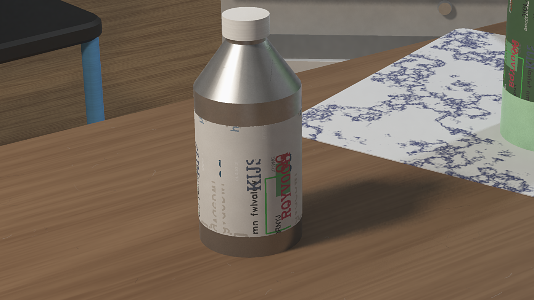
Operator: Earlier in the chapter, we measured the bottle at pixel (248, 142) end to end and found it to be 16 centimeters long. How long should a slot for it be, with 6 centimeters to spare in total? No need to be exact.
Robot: 22 centimeters.
